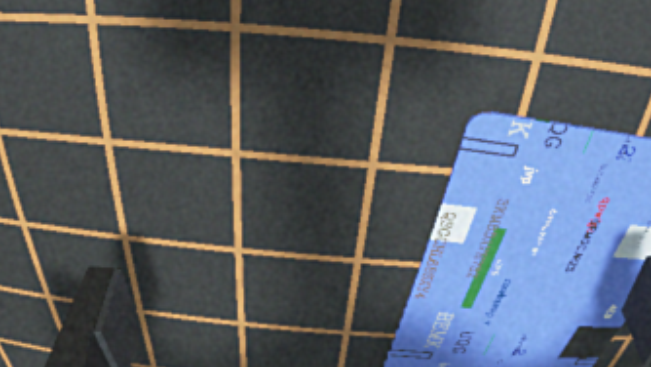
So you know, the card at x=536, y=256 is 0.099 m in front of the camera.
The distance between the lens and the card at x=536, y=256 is 0.099 m.
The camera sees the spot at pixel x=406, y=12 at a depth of 0.074 m.
